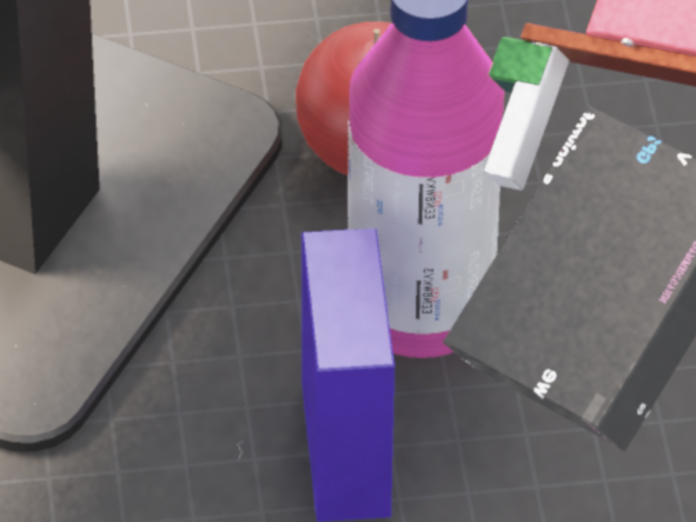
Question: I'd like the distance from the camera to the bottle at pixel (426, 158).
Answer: About 1.68 metres.

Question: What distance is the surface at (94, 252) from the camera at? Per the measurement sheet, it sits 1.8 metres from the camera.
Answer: 1.8 metres.

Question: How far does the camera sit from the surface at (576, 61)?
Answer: About 1.53 metres.

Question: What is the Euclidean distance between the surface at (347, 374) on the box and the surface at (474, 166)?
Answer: About 0.11 metres.

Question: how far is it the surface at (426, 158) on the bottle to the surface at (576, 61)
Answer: About 0.16 metres.

